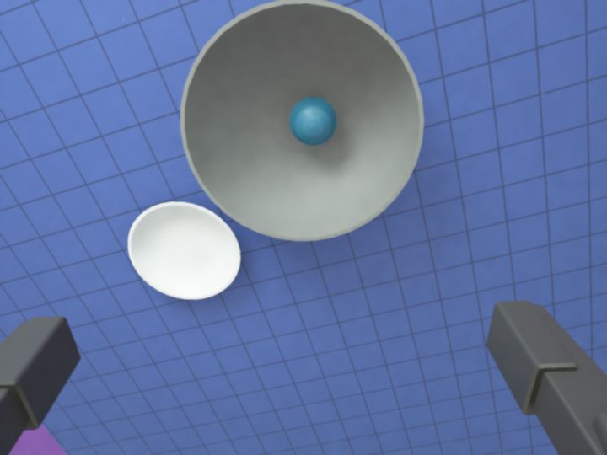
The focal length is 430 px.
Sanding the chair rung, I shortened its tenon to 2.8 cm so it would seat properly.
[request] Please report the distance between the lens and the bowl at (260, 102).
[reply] 37.6 cm
